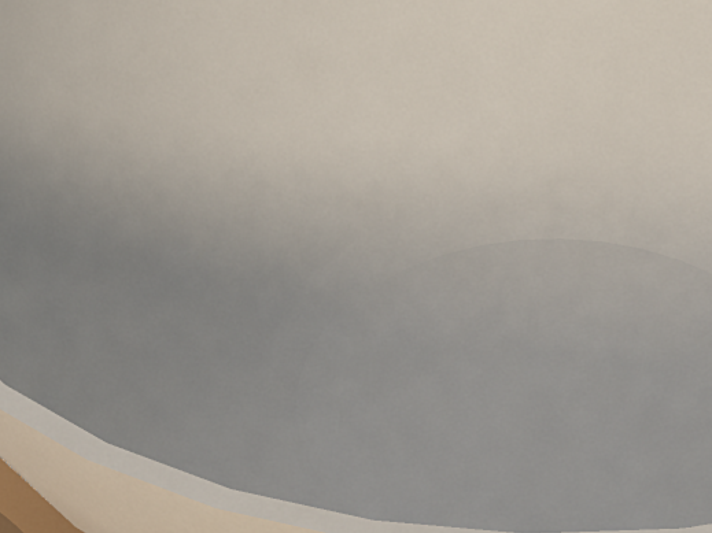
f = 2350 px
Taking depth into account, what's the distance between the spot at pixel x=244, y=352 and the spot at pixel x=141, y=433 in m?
0.028 metres.
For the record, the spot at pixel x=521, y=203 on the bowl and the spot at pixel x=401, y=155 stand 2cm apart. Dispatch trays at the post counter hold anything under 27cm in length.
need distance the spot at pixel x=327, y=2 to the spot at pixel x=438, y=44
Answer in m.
0.019 metres.
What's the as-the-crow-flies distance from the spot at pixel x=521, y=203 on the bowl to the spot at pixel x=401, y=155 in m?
0.02 metres.
